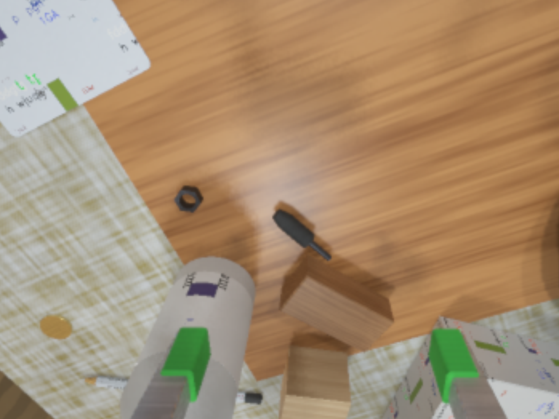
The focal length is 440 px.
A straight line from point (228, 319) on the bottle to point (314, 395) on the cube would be 8.2 cm long.
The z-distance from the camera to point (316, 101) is 21.9 cm.
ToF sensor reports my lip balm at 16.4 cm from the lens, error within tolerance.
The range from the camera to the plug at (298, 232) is 24.4 cm.
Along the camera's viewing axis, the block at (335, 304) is 25 cm out.
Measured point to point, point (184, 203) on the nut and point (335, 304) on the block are 10.3 cm apart.
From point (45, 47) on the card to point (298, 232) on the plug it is 15.3 cm.
